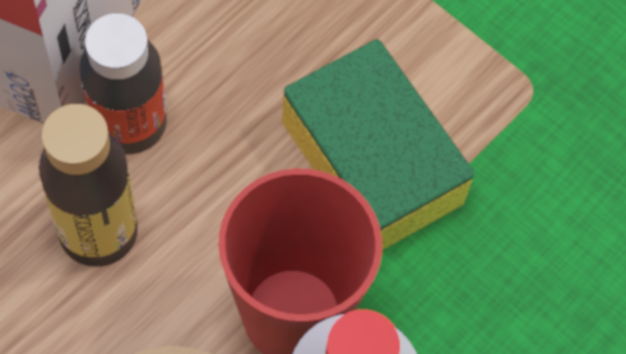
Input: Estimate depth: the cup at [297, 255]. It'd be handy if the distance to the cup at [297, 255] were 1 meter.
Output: 0.756 meters.
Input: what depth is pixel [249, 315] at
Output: 0.685 meters.
